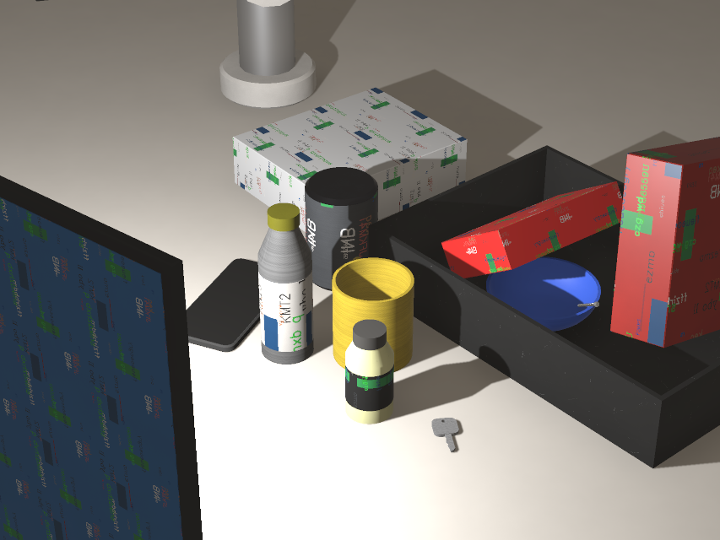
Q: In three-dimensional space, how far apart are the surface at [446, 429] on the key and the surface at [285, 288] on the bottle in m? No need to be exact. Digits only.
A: 0.2
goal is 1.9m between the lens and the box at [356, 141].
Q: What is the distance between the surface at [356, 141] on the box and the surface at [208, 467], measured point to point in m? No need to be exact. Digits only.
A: 0.5
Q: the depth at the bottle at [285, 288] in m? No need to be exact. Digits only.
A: 1.5
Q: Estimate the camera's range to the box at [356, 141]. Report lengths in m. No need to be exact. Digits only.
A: 1.8
